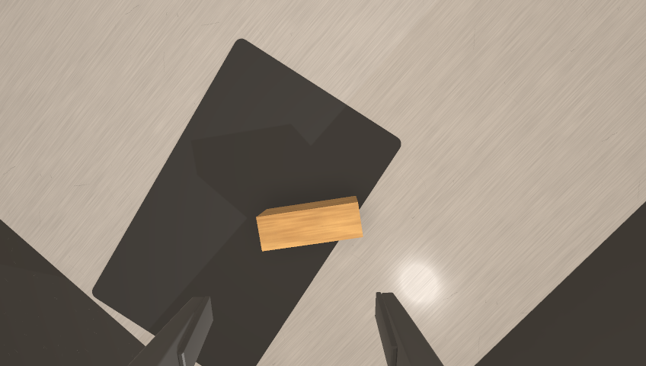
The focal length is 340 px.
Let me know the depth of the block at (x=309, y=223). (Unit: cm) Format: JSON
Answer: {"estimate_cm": 39.4}
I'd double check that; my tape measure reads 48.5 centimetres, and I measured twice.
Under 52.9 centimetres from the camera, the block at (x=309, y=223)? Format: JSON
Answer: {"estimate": true}
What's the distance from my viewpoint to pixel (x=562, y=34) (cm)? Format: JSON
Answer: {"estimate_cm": 51}
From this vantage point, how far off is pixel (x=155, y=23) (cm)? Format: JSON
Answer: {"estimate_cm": 54.2}
